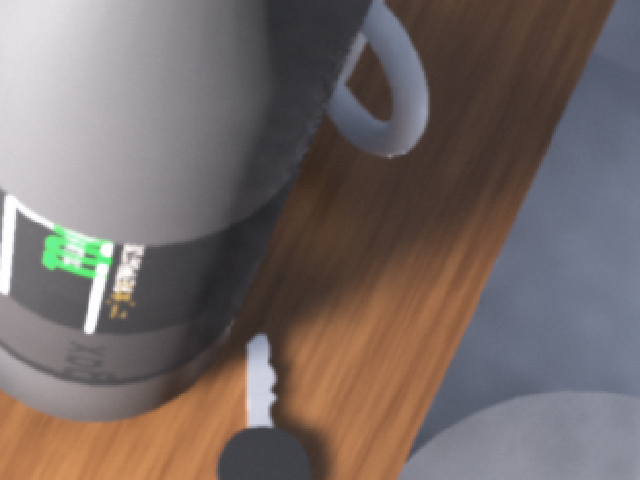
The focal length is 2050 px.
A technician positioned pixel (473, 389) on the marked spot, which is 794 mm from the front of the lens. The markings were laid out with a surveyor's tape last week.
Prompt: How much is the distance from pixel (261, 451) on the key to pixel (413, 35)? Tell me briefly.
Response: Straight line: 167 mm.

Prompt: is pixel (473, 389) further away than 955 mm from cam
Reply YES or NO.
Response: NO

